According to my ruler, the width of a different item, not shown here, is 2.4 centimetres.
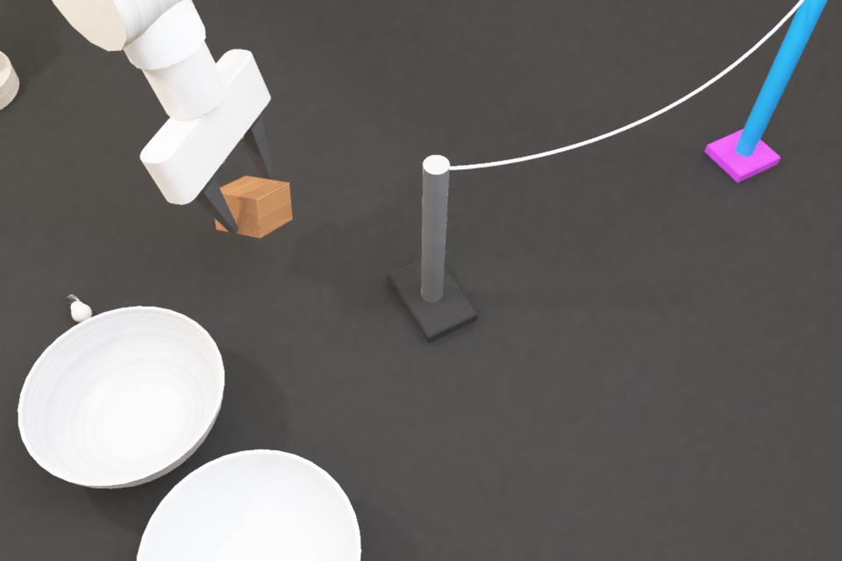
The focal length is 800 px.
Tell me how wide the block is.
6.3 centimetres.

